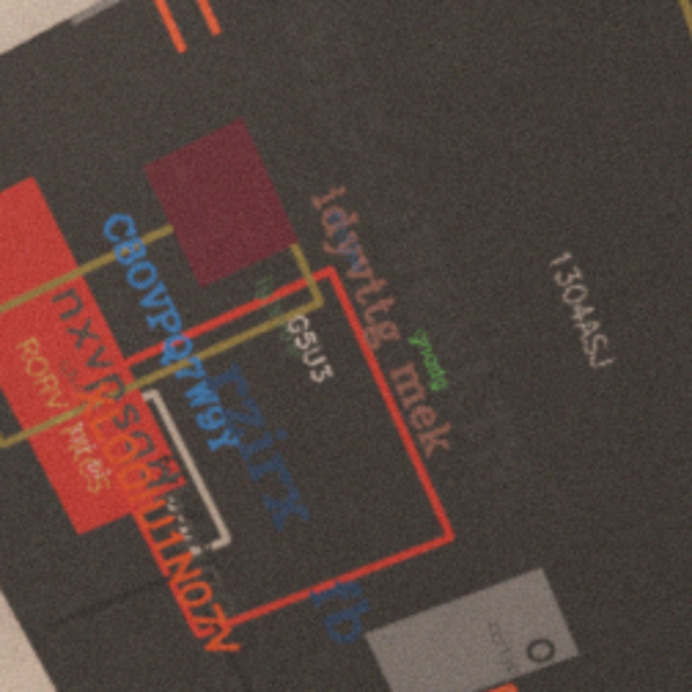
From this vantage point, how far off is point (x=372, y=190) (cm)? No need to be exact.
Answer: Approx. 27 centimeters.
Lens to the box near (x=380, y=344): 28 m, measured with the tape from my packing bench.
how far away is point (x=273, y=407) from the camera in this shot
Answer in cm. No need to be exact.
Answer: Approx. 28 centimeters.
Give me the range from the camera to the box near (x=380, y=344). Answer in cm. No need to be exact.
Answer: I think there's been a mix-up: it looks like 28 centimeters, not 28 m.
